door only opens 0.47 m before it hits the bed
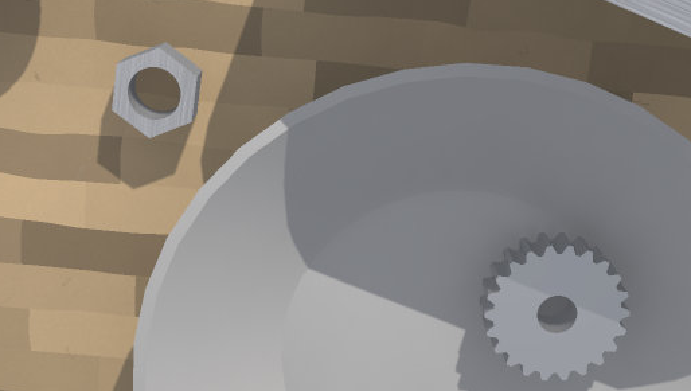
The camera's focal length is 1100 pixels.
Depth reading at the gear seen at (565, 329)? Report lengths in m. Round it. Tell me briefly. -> 0.27 m or so.
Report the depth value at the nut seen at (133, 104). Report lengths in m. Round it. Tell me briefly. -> 0.27 m, roughly.
